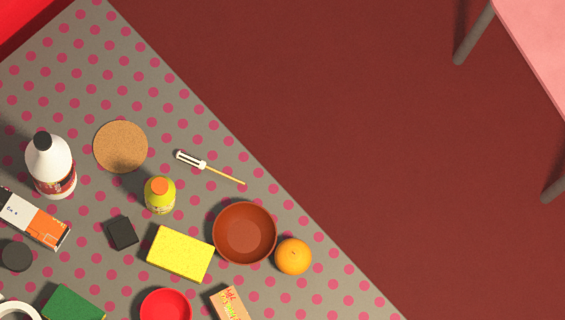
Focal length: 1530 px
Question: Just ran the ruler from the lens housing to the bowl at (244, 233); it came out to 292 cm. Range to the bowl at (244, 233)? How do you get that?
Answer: Depth = 292.0 cm (your figure)
Answer: 292.0 cm
